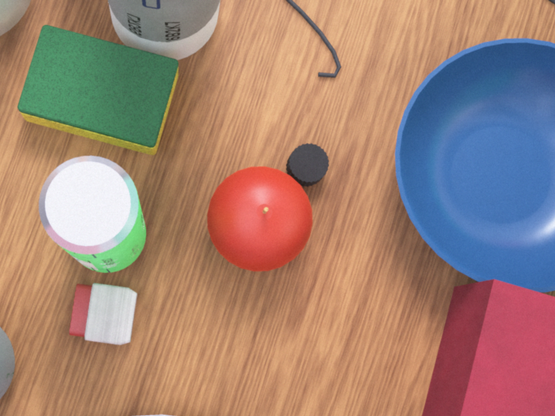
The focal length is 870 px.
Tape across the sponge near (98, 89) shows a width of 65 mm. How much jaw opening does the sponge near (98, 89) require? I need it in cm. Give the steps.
Real span ≈ 6.5 cm (your figure)
There's nothing to calculate: the width is 6.5 cm.
